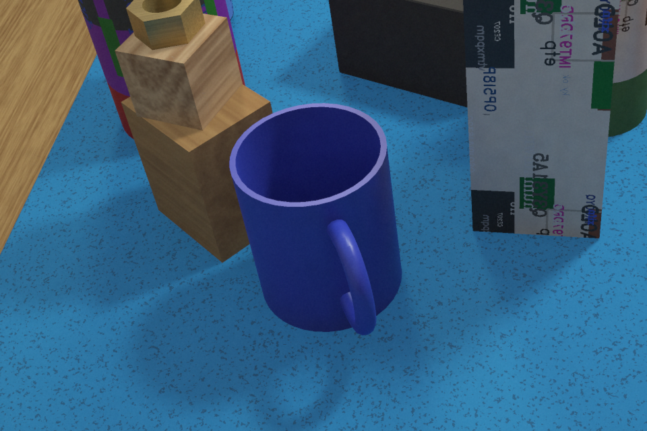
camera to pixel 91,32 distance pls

0.596 m

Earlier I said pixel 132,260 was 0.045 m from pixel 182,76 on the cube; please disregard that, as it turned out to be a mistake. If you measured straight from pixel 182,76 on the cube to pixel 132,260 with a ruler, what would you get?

0.13 m

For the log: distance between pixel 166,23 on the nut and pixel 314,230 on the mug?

0.128 m

